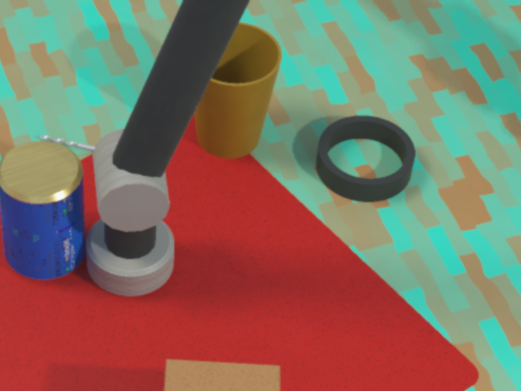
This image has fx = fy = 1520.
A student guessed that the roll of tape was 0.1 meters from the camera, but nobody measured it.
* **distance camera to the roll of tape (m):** 1.47
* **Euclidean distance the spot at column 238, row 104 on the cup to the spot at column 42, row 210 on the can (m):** 0.23
